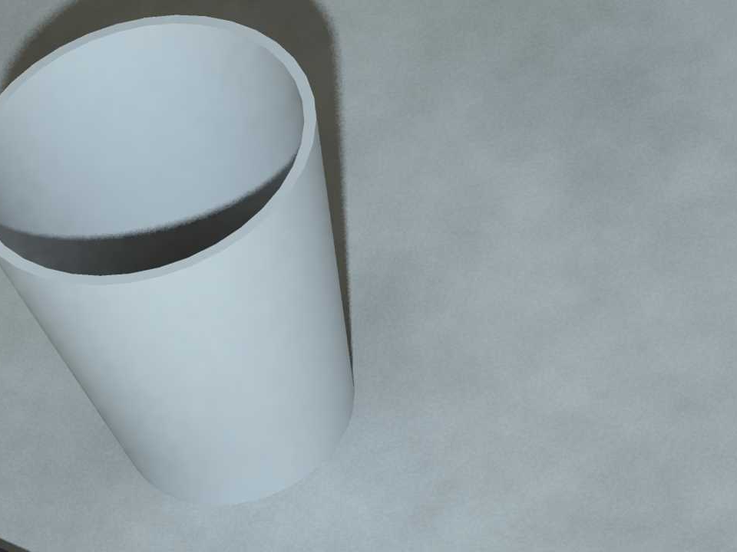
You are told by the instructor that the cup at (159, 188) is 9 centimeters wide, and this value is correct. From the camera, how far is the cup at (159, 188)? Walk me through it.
Actual size = 9.0 cm, as given
Endpoints: (54, 347), (322, 167)
Apparent size = √((322 − 54)² + (347 − 167)²) = 323 px
Focal length ≈ 3700 px
Depth = focal length × actual size ÷ apparent size = 3700 × 9.0 ÷ 323 = 103.1 cm
